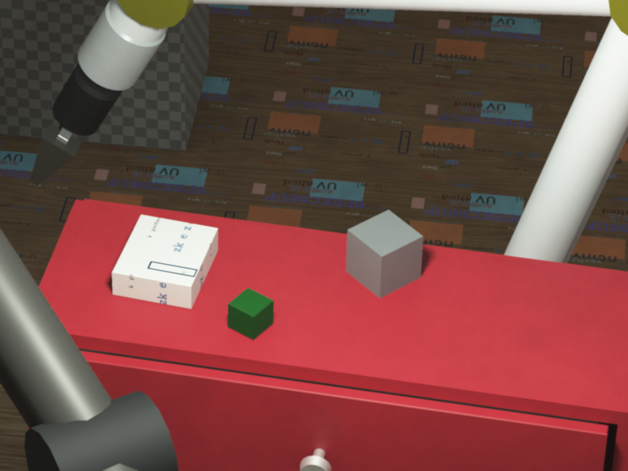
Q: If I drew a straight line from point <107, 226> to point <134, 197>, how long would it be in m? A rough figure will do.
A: The distance is about 1.8 metres.
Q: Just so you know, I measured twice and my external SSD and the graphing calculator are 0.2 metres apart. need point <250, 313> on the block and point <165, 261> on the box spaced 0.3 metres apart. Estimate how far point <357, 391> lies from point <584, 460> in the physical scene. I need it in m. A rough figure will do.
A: Estimated: 0.2 metres.
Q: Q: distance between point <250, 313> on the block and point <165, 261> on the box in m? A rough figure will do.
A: Roughly 0.1 metres.
